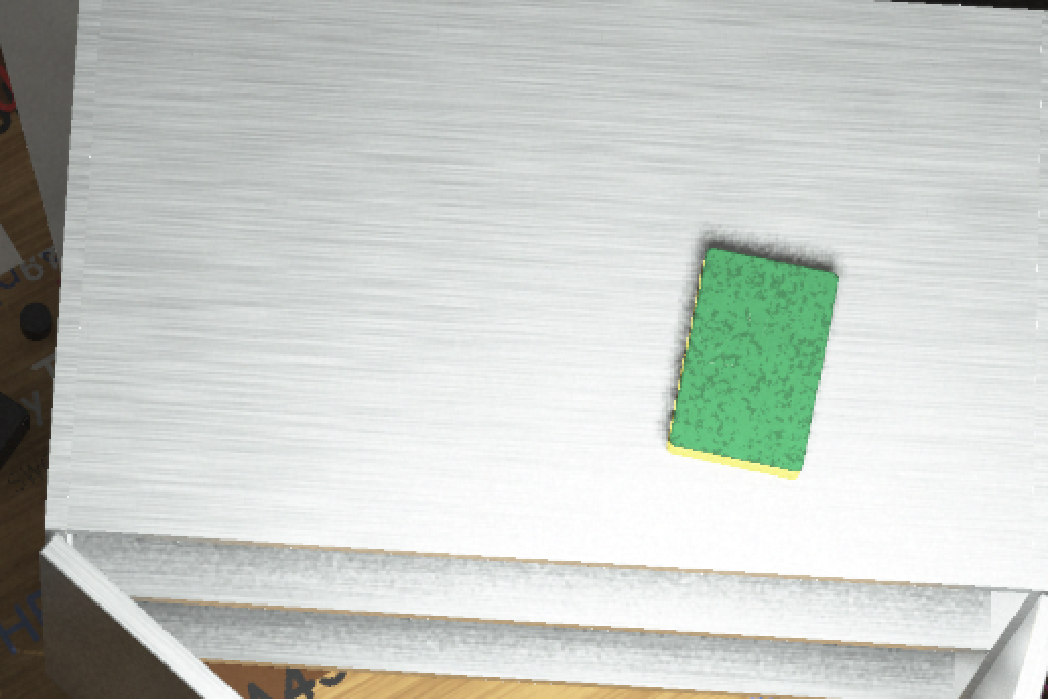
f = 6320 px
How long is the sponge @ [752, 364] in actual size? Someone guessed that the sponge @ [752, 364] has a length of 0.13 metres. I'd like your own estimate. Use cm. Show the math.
Depth ≈ 328.7 cm
Opposite edges: (732, 465), (773, 260)
Span in pixels = √((773 − 732)² + (465 − 260)²) = 209 px
Actual span = depth × span in pixels / focal length = 328.7 × 209 / 6320 = 10.9 cm
